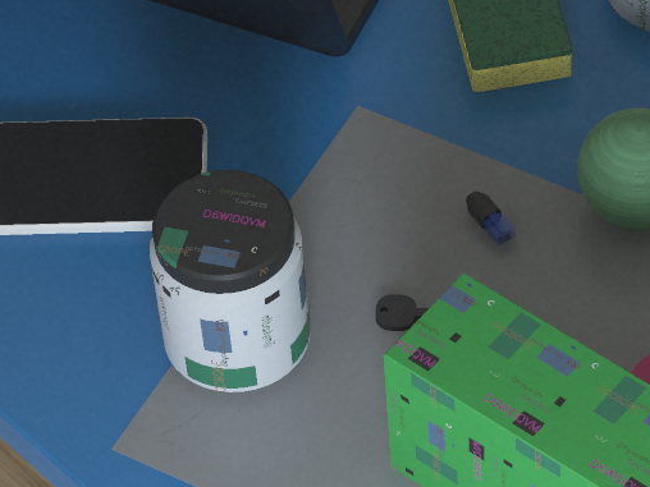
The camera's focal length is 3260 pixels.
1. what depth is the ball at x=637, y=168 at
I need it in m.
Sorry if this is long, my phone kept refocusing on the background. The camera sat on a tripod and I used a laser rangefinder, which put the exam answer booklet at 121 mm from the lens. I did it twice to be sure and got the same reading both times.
approx. 1.75 m
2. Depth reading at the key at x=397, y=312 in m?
approx. 1.77 m
